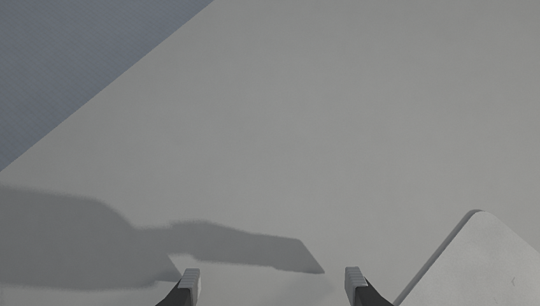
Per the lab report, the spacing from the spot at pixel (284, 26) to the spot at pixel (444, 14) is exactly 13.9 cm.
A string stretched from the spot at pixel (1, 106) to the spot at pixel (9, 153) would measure 21.9 cm.
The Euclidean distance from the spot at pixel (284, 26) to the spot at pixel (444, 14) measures 13.9 cm.
